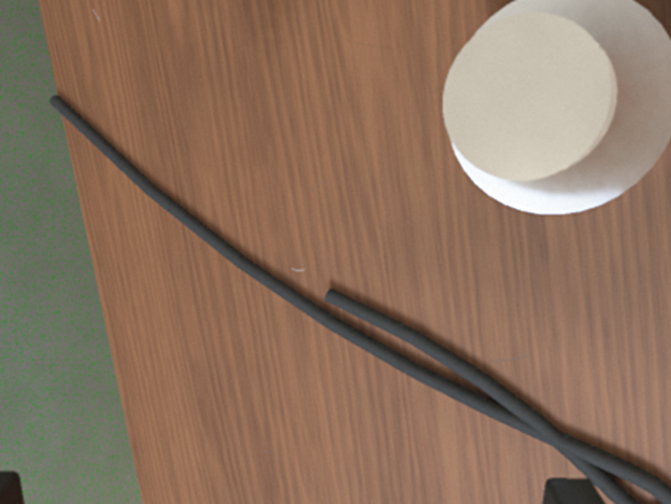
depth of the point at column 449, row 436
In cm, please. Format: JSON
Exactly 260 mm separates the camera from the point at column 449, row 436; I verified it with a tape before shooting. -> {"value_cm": 26}
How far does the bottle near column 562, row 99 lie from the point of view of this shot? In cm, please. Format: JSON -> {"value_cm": 10.6}
